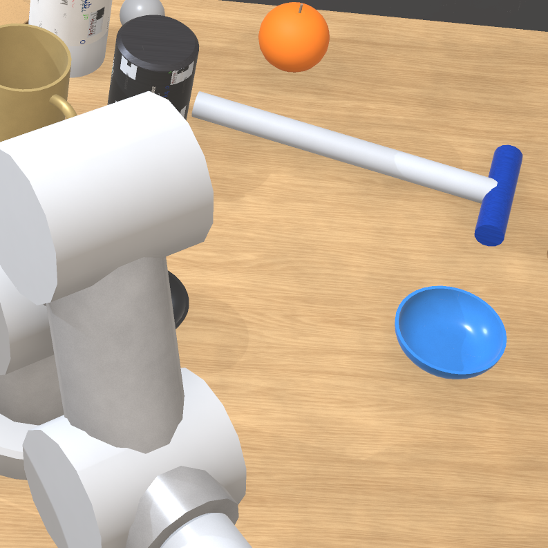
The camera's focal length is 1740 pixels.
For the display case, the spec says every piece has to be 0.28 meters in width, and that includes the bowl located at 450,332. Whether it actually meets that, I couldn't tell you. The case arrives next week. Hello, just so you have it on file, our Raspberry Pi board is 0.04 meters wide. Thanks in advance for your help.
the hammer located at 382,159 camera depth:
1.6 meters
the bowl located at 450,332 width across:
0.1 meters
